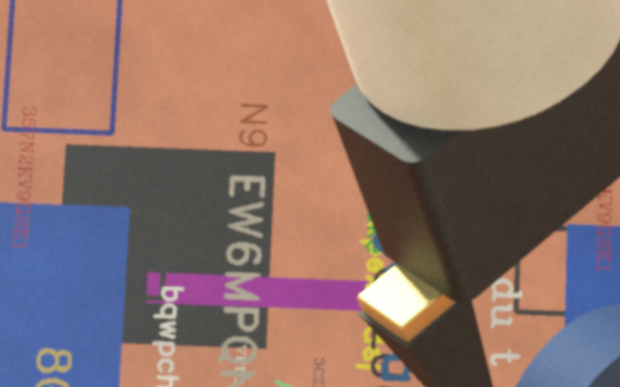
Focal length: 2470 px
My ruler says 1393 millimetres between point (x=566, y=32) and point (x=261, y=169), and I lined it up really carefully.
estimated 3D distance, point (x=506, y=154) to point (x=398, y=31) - 66 millimetres.
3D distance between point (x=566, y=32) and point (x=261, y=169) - 1393 millimetres.
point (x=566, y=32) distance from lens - 711 millimetres.
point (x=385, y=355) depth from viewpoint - 2061 millimetres.
